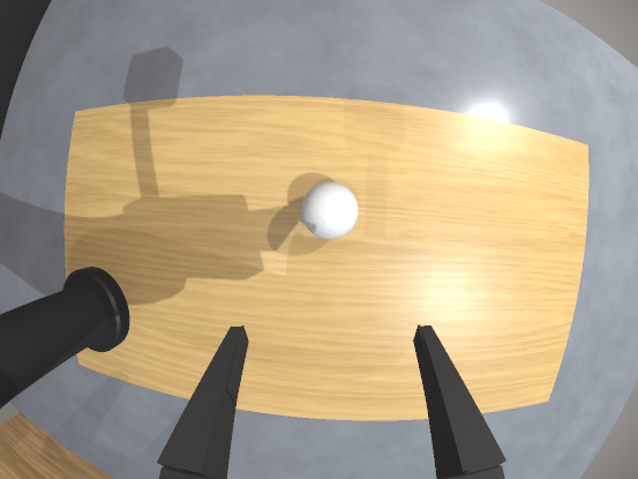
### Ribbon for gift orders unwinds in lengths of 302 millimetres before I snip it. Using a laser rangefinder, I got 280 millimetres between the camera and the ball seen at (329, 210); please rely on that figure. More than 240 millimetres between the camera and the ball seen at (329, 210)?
Yes.

